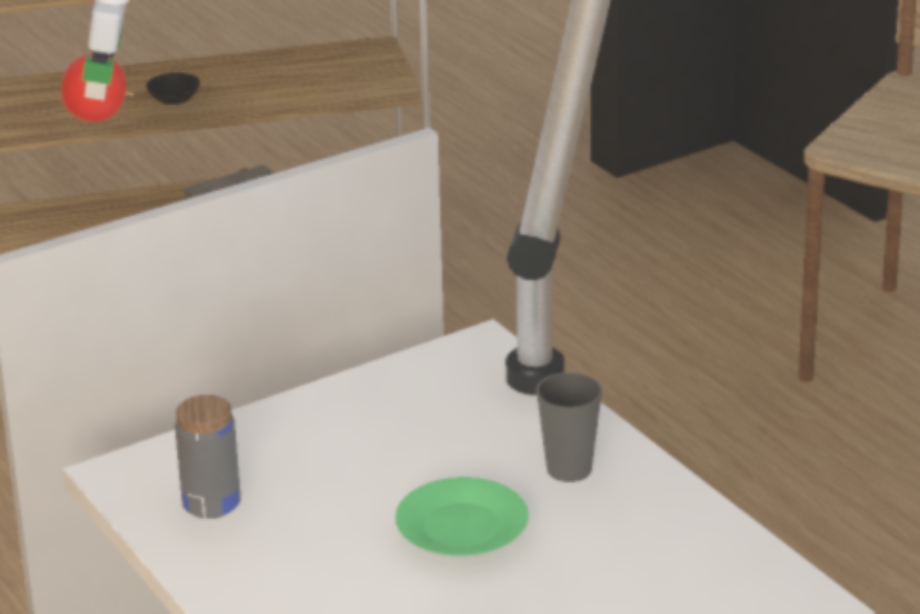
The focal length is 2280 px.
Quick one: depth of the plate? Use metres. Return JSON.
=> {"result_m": 2.59}
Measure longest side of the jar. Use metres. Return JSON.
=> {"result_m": 0.14}
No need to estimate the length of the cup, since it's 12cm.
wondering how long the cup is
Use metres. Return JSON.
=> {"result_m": 0.12}
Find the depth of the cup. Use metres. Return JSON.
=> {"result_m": 2.49}
